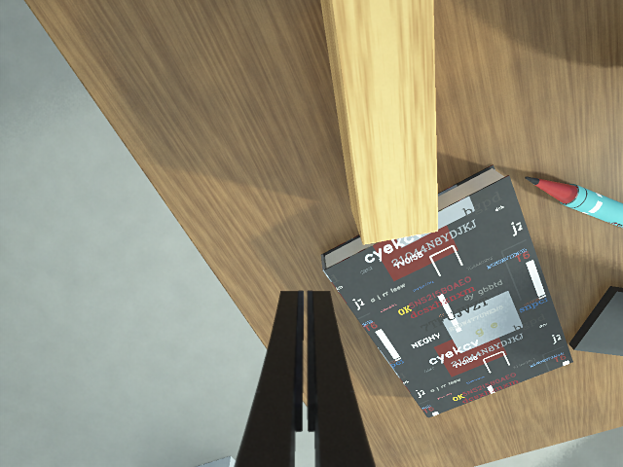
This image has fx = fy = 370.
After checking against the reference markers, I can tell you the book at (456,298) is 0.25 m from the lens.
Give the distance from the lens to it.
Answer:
0.25 m
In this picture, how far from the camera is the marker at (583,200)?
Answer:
0.225 m
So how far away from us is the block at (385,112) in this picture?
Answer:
0.162 m
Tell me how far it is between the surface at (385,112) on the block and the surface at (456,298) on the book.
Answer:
0.147 m
